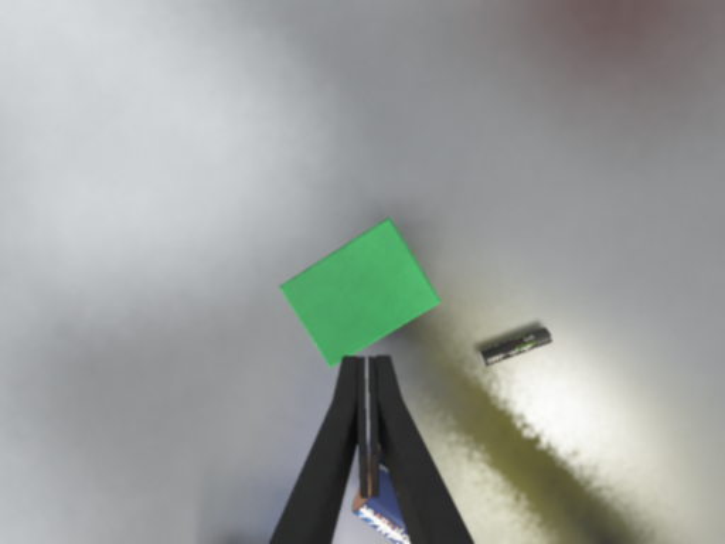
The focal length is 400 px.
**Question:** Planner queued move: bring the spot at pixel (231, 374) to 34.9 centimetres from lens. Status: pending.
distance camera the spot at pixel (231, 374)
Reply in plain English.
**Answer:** That's 27.6 centimetres.

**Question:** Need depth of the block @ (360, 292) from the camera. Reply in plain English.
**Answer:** 20.9 centimetres or so.

